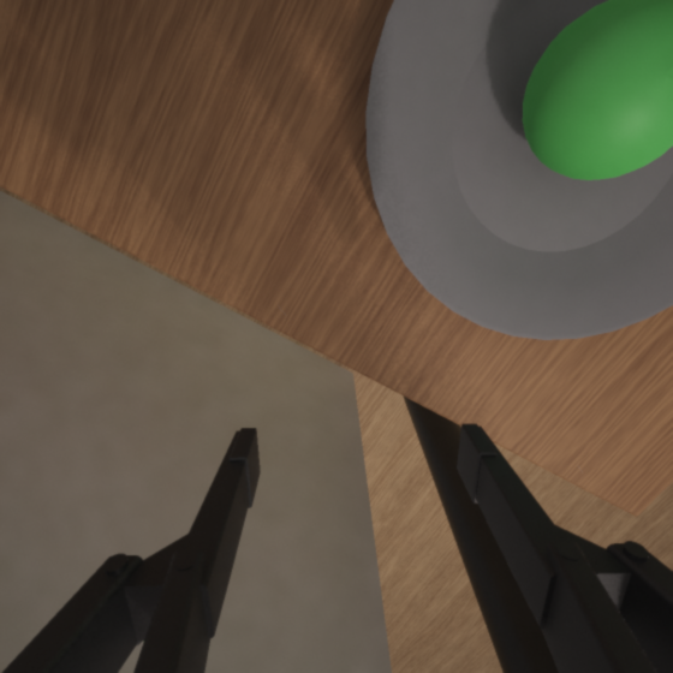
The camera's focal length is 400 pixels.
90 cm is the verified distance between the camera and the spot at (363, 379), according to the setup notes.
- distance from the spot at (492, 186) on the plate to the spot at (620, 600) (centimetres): 13
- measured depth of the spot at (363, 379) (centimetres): 90
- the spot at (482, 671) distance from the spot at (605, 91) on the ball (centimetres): 164
